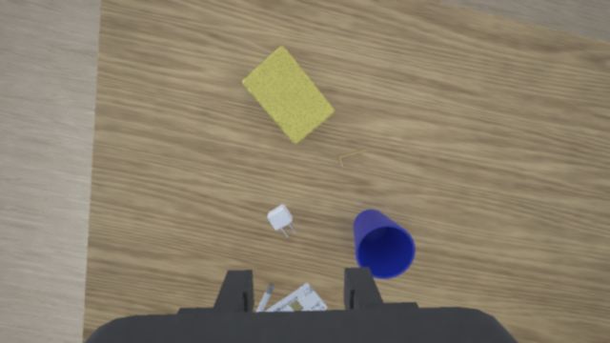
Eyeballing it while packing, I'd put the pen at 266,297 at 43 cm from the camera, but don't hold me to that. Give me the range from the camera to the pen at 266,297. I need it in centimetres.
45.2
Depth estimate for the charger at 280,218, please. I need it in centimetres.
41.6
